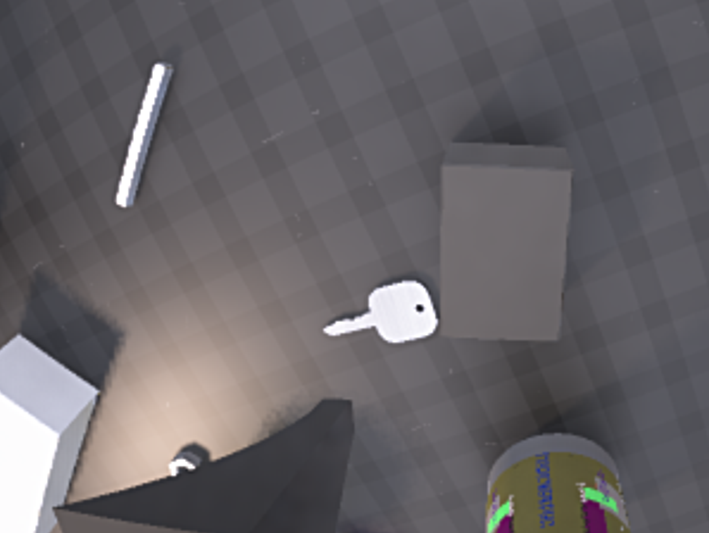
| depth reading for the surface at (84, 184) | 30.9 cm |
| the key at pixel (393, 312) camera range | 29.5 cm |
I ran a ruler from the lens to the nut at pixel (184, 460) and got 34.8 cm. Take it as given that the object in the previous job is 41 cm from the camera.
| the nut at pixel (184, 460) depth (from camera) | 34.8 cm |
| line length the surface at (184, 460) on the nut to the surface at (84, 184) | 15 cm |
